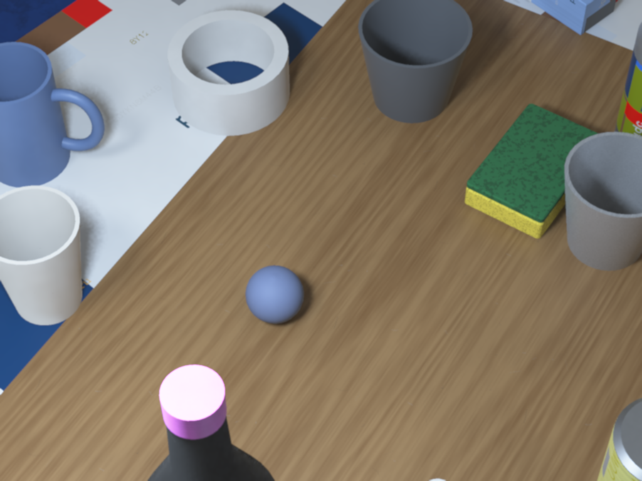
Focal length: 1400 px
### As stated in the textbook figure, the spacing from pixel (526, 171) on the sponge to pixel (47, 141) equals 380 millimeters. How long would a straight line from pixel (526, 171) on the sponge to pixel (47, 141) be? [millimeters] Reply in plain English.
It comes to 380 millimeters.

